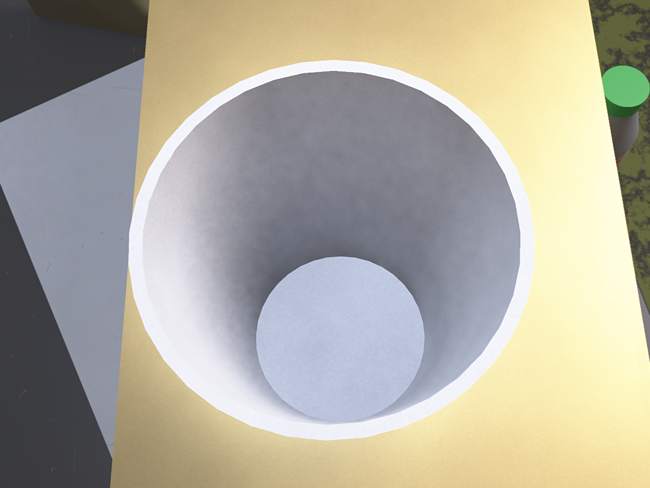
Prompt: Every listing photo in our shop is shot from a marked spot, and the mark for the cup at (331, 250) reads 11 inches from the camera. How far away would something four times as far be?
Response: 44 inches

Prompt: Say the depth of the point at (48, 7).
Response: 28.8 inches

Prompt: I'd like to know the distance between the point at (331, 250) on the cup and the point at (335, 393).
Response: 2 inches

